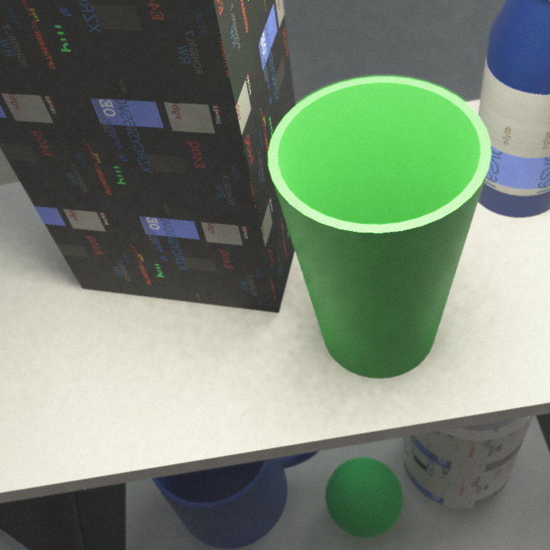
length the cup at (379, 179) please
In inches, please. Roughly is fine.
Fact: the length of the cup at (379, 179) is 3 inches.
3 inches
